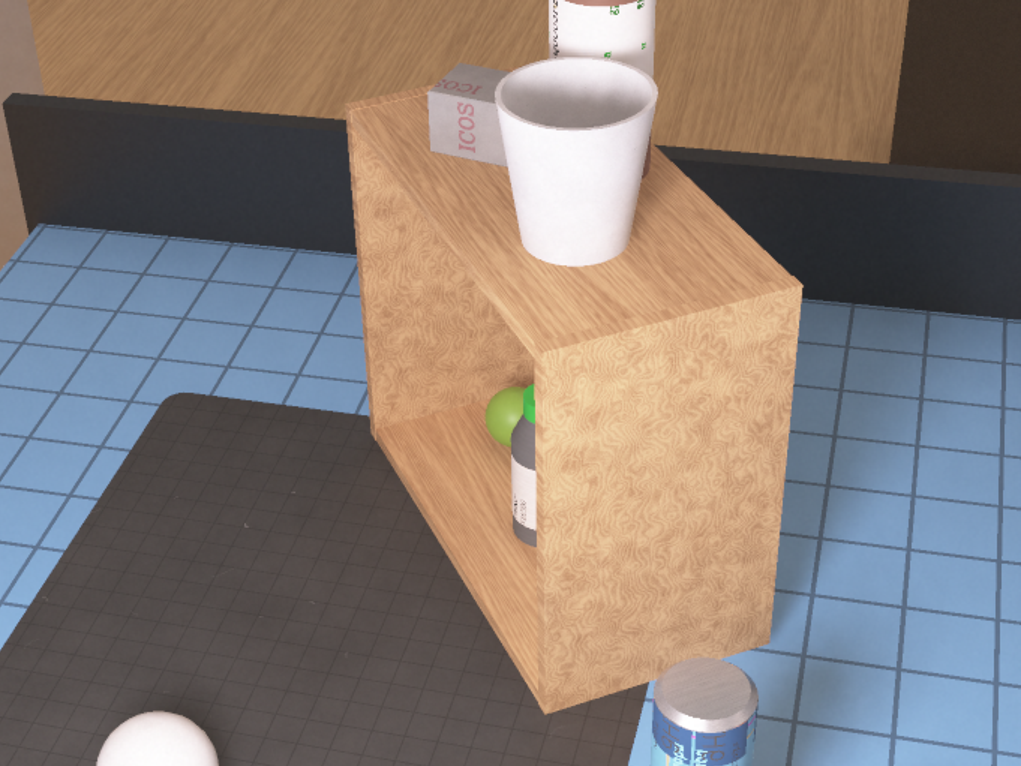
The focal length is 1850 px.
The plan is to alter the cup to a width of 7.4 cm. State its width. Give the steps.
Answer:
Depth ≈ 99.2 cm
Endpoints: (510, 172), (647, 147)
Span in the image = √((647 − 510)² + (172 − 147)²) = 139 px
Actual span = depth × span in the image / focal length = 99.2 × 139 / 1850 = 7.5 cm
